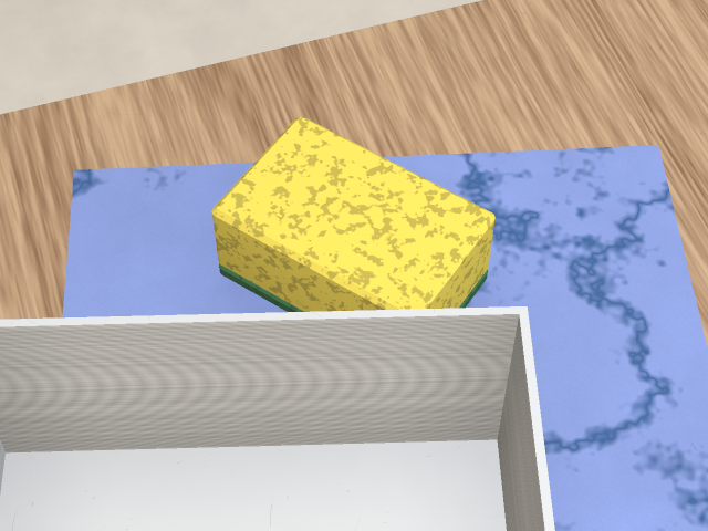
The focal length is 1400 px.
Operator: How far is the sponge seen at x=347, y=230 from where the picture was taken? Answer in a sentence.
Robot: The camera is 510 mm from the sponge seen at x=347, y=230.
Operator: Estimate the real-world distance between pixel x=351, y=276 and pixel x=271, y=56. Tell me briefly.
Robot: Around 159 mm, point to point.
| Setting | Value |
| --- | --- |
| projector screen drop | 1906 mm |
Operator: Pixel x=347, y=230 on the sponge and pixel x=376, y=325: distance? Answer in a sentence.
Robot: My estimate is 78 mm.
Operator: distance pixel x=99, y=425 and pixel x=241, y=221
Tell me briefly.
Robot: Around 90 mm, point to point.
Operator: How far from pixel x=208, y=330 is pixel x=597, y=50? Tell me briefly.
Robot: Around 267 mm.
